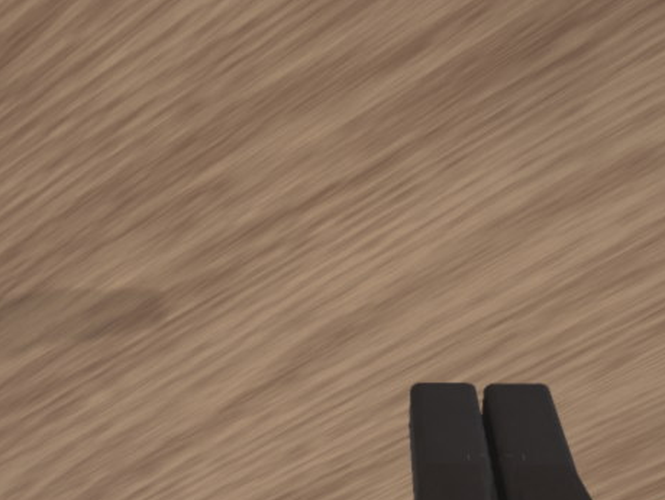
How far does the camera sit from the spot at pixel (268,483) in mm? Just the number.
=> 188
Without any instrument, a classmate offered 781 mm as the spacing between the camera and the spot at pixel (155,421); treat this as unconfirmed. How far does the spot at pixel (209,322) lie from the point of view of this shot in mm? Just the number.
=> 167
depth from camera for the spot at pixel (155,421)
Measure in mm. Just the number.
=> 181
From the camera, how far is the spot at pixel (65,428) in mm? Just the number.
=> 183
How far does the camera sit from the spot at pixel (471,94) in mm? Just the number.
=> 140
